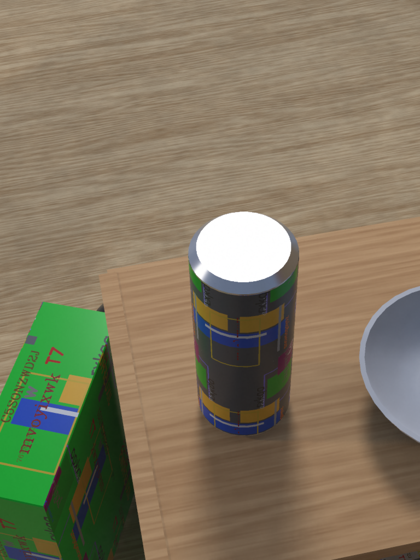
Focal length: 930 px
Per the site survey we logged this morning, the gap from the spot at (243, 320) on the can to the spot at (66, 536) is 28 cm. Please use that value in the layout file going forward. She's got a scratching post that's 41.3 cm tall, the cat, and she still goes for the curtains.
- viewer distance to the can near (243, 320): 44.5 cm
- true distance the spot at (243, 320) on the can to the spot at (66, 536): 28 cm
